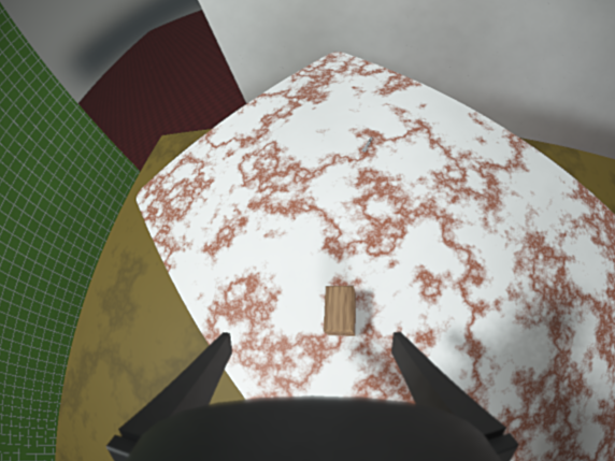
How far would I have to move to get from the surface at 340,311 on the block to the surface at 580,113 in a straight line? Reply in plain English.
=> A string stretched from the surface at 340,311 on the block to the surface at 580,113 would measure 726 millimeters.
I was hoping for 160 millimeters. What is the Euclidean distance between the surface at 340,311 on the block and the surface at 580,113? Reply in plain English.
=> The vector from the surface at 340,311 on the block to the surface at 580,113 has a length of 726 millimeters.
